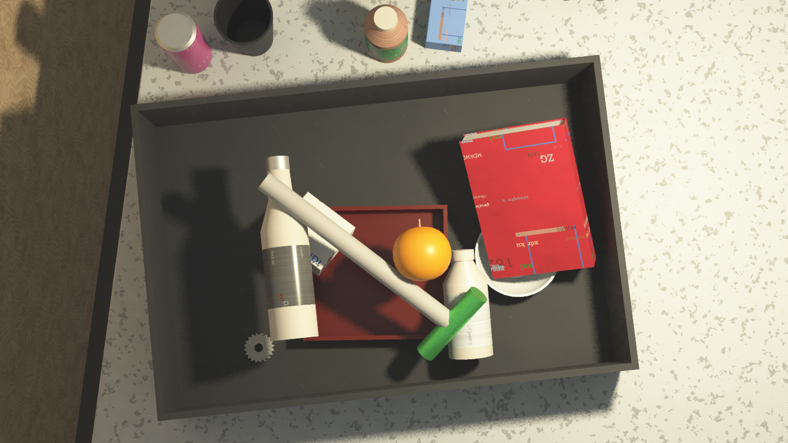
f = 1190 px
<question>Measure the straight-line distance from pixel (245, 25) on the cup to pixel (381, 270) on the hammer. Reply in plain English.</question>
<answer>That's roughly 0.41 m.</answer>
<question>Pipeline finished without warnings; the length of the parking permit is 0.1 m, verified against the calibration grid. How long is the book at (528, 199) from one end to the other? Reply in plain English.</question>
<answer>Around 0.2 m long.</answer>
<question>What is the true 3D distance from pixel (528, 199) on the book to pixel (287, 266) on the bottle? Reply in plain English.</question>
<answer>0.32 m</answer>
